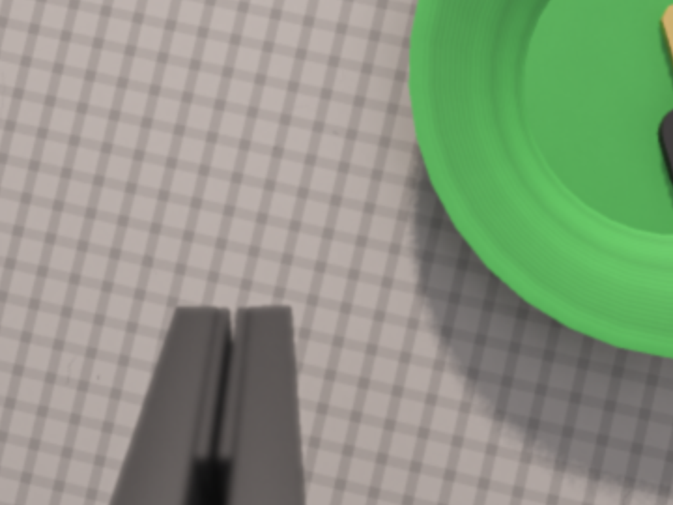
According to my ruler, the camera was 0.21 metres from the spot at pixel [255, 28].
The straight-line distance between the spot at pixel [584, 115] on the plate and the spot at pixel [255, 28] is 0.093 metres.
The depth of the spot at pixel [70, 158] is 0.208 metres.
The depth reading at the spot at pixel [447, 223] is 0.205 metres.
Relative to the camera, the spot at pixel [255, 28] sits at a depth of 0.21 metres.
